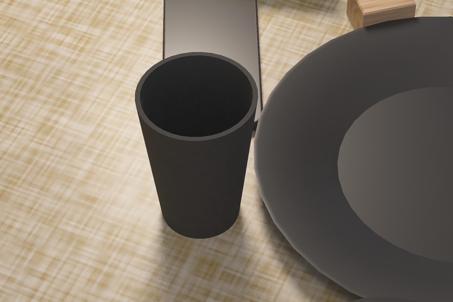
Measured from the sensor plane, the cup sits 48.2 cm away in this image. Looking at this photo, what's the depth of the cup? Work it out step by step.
Distance ≈ 48.2 cm (your figure)
Answer: 48.2 cm
